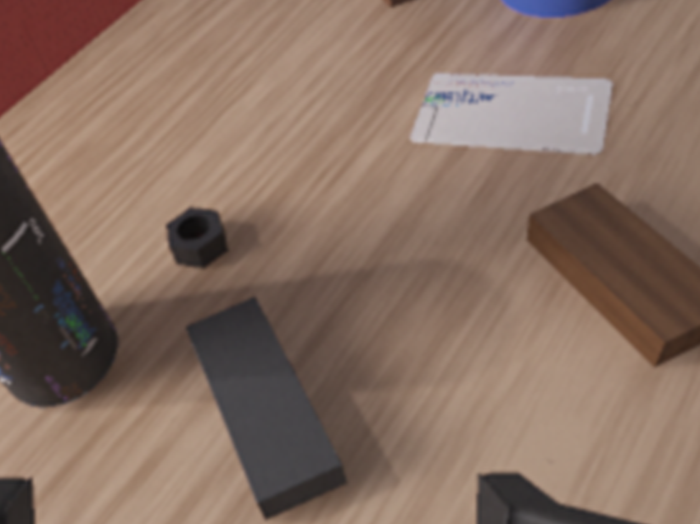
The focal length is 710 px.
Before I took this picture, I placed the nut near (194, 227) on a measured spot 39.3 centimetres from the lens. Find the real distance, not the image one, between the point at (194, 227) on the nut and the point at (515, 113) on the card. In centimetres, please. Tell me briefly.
It comes to 19.5 centimetres.

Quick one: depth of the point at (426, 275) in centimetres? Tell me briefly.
36.2 centimetres.

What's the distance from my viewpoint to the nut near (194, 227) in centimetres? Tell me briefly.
According to the information above, 39.3 centimetres.

